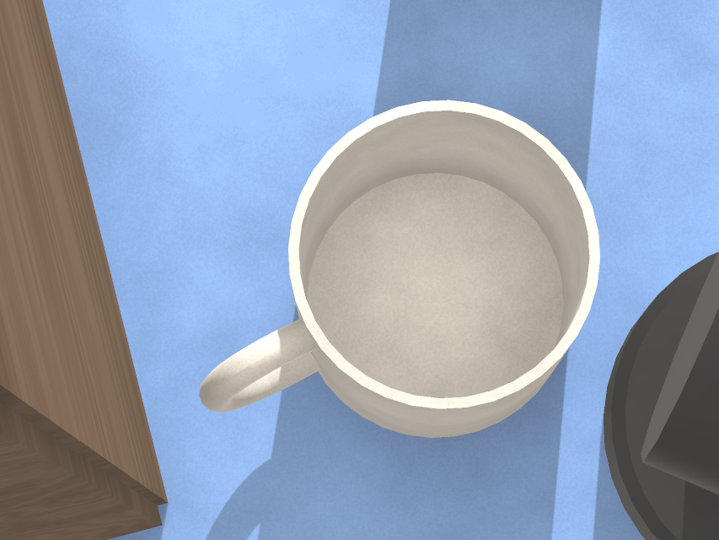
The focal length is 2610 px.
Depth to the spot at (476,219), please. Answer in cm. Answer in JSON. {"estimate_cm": 84.1}
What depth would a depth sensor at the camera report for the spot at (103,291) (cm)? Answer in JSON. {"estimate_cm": 78.3}
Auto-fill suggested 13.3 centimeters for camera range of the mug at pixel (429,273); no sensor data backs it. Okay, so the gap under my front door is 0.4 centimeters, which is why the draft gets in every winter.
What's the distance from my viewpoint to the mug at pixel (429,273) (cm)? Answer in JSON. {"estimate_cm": 83.8}
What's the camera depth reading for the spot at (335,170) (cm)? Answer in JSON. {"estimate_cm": 75.8}
